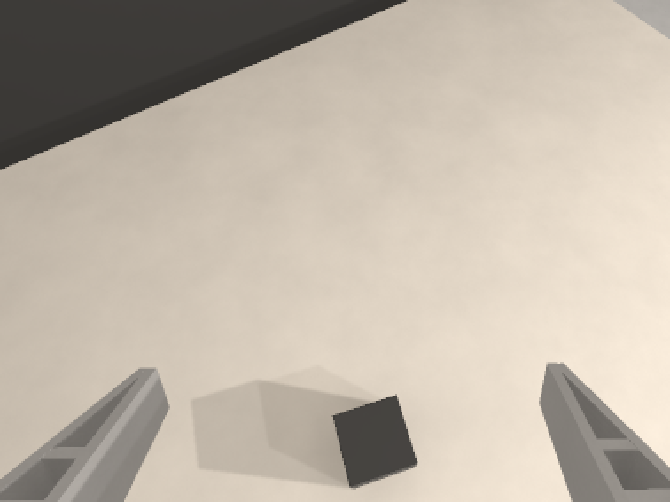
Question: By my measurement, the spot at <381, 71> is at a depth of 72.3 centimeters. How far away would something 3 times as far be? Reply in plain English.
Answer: That comes to 216.9 centimeters.

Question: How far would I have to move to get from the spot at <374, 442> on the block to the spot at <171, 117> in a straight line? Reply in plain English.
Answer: Straight line: 54.7 centimeters.

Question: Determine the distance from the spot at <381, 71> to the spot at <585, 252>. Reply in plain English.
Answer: I get 41.7 centimeters.

